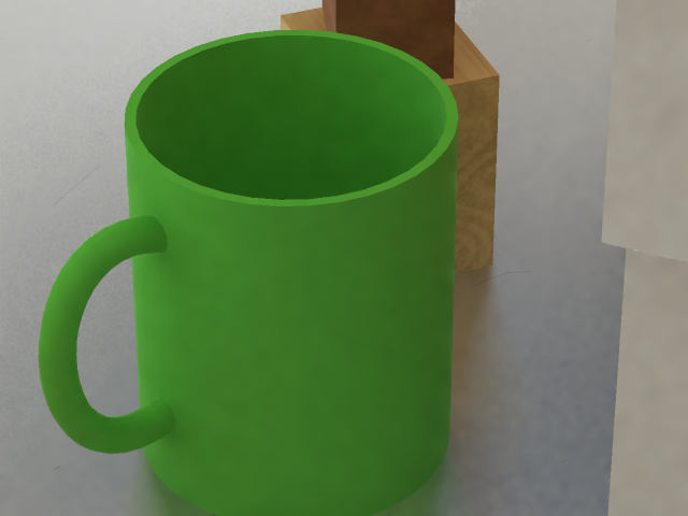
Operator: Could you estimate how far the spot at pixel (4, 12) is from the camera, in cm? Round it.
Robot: 99
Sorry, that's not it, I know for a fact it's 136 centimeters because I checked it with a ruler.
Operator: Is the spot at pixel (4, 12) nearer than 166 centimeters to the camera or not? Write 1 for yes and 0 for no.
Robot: 1
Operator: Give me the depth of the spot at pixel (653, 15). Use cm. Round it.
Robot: 87
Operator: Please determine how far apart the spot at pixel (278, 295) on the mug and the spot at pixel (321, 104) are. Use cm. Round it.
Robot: 12
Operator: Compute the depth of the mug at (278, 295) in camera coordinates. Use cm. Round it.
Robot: 98
